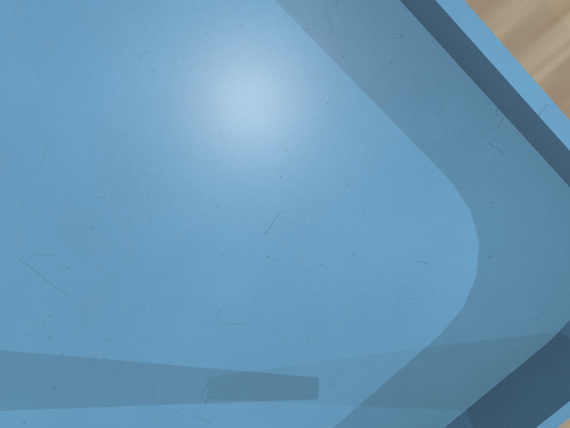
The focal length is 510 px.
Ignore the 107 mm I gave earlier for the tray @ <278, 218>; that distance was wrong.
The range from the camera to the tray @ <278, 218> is 112 mm.
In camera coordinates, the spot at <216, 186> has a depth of 109 mm.
